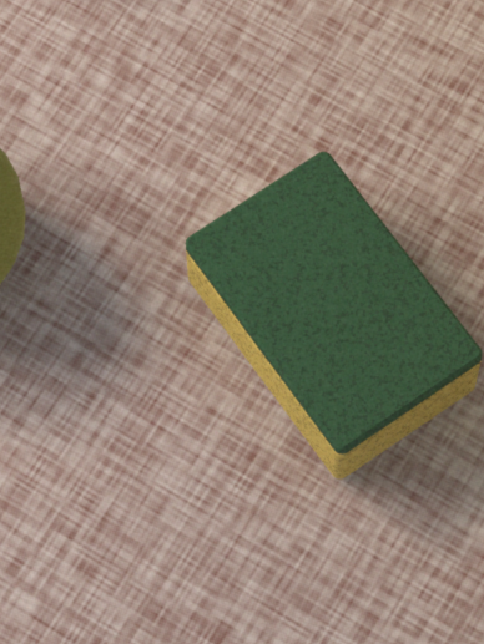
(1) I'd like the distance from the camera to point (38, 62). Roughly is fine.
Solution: Approx. 91 centimetres.
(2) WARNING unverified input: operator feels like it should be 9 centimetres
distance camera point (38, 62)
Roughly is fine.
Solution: Approx. 91 centimetres.
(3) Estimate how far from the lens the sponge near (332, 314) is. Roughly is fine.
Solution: Approx. 85 centimetres.
